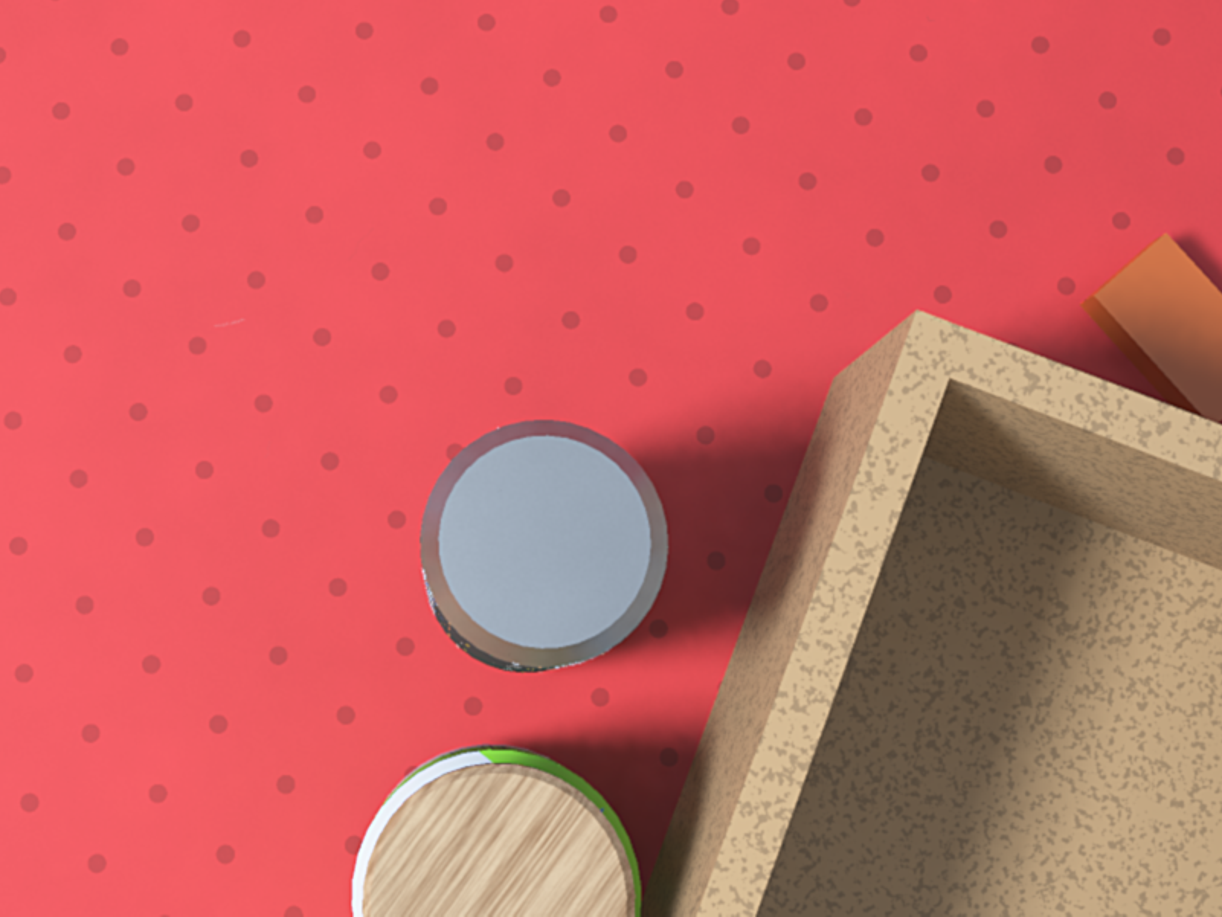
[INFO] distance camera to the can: 53.1 centimeters
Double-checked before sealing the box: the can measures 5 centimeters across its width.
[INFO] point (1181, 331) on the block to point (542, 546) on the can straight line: 21 centimeters
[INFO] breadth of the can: 5 centimeters
